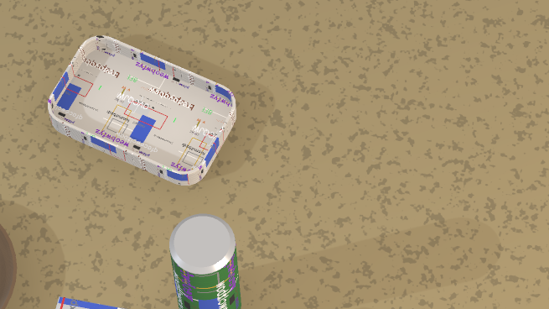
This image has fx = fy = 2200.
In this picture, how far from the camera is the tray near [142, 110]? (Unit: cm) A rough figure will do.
197 centimeters
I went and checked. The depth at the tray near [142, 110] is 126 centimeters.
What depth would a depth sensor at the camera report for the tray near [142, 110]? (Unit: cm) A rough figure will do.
126 centimeters
